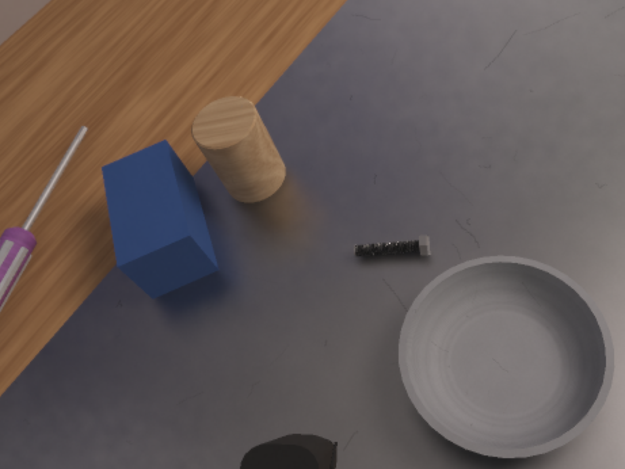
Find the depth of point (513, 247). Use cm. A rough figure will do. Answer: 29 cm
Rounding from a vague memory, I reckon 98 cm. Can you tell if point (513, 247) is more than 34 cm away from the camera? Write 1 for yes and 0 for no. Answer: 0
